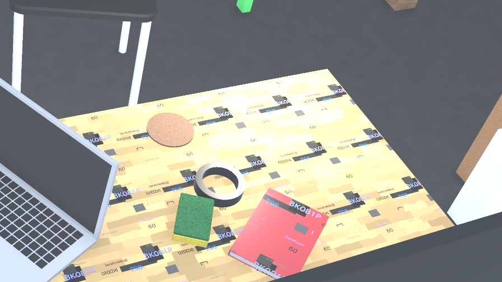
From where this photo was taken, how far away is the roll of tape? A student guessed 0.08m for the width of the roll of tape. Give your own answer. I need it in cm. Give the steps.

True span ≈ 10.2 cm
Edge pixels: (195, 176), (243, 192)
Span in pixels = √((243 - 195)² + (192 - 176)²) = 51 px
Focal length ≈ 840 px
Distance = focal length × true span / span in pixels = 840 × 10.2 / 51 = 168.0 cm
